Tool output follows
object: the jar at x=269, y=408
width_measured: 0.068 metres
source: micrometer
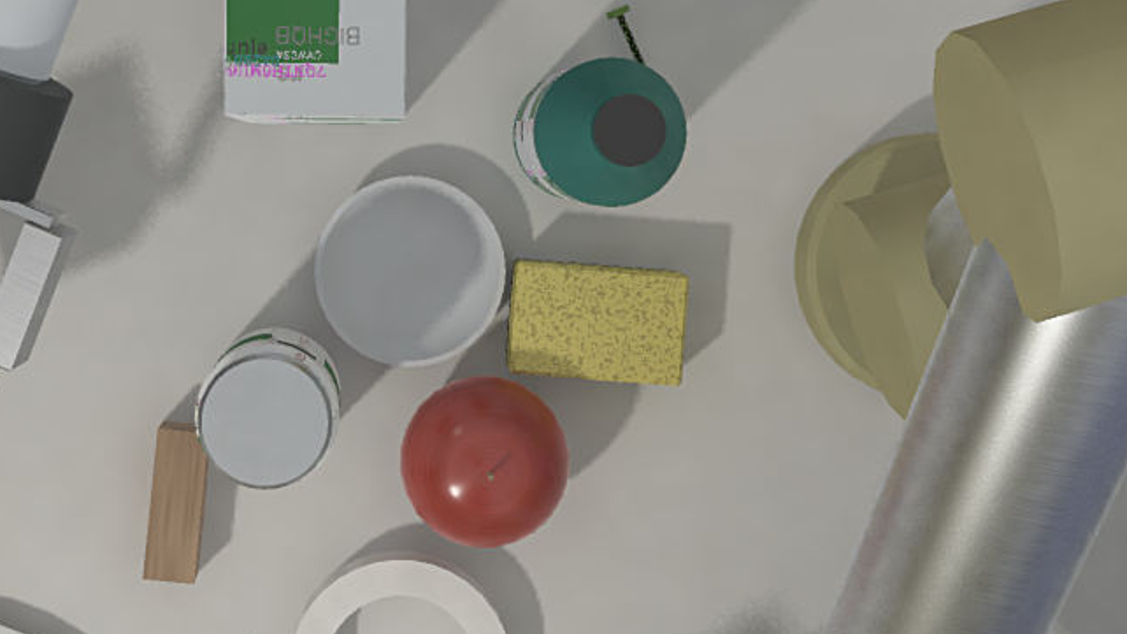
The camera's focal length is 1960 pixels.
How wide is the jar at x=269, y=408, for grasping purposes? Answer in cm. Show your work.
Actual size = 6.8 cm (from the question)
No estimate is needed, so the answer is 6.8 cm.
